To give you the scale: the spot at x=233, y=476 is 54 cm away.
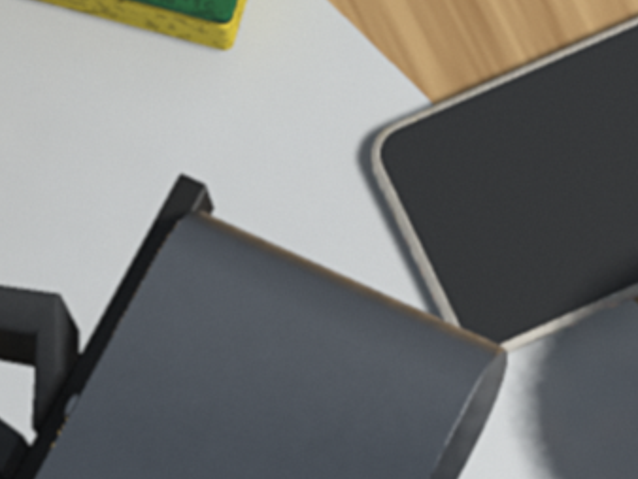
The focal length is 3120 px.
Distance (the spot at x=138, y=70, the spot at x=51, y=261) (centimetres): 6
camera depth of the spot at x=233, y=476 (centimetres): 54
